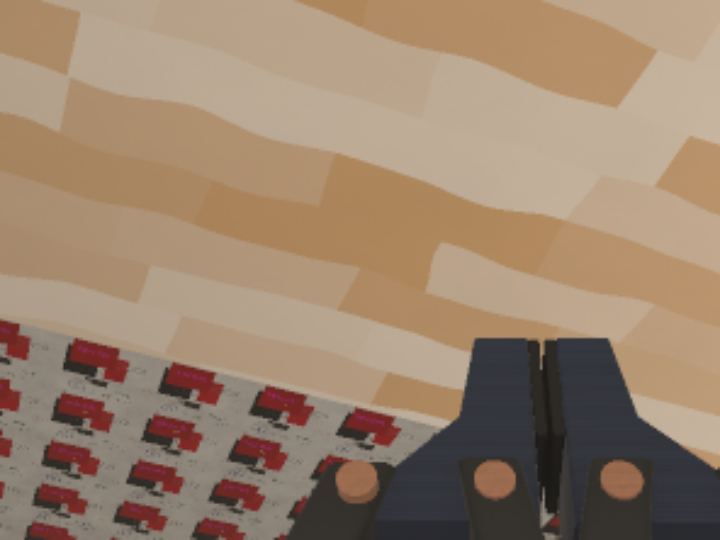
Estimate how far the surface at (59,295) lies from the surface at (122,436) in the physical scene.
approximately 1708 millimeters
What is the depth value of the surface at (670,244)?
approximately 353 millimeters
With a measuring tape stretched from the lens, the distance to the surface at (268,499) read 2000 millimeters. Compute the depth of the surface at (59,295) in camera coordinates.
approximately 364 millimeters
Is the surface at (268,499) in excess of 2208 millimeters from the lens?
no
